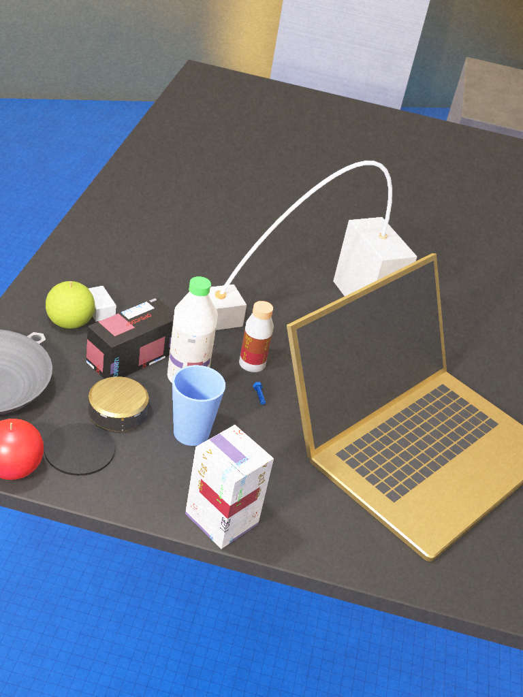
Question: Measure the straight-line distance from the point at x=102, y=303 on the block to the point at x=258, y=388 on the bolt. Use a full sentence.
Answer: Measured in 3D, the distance from the point at x=102, y=303 on the block to the point at x=258, y=388 on the bolt is 29.5 cm.

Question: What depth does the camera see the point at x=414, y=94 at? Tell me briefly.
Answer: The scene depth at the point at x=414, y=94 is 437.3 cm.

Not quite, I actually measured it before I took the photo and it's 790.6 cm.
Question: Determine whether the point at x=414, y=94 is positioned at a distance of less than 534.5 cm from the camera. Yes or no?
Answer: no

